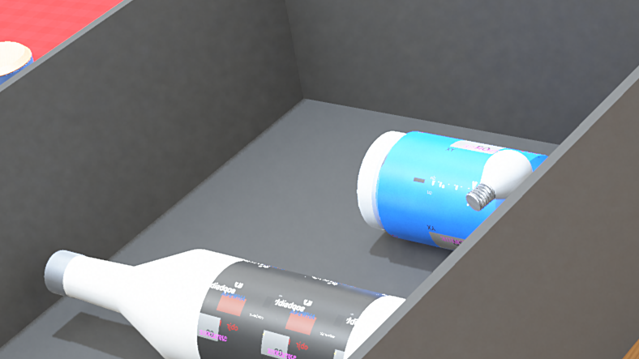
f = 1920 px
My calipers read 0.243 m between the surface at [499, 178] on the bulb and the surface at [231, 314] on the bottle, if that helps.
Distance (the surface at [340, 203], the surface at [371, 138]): 0.118 m.
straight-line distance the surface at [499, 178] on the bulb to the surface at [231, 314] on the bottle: 0.243 m.
